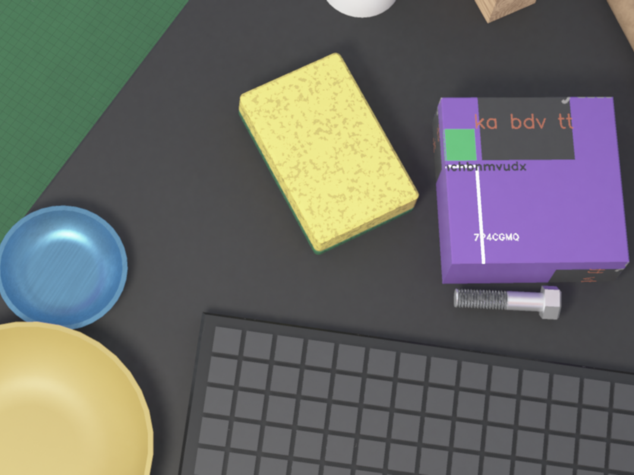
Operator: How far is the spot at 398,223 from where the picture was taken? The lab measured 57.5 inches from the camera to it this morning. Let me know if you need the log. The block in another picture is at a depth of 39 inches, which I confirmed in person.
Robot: It's 57.5 inches away.
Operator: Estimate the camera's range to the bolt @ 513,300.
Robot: 56.2 inches from the camera.
